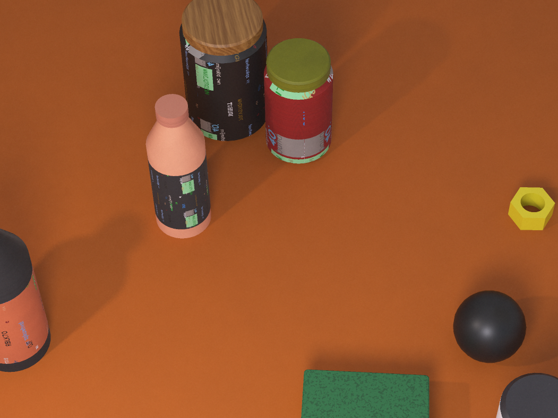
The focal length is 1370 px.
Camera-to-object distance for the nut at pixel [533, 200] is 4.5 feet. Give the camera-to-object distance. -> 4.5 feet
